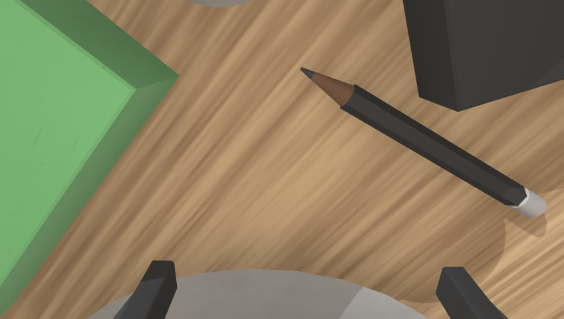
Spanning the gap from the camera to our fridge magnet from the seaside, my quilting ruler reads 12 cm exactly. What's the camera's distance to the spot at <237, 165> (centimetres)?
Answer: It's about 12.6 cm away.
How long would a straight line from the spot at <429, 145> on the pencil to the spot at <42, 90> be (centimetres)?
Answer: Approximately 12.1 cm.
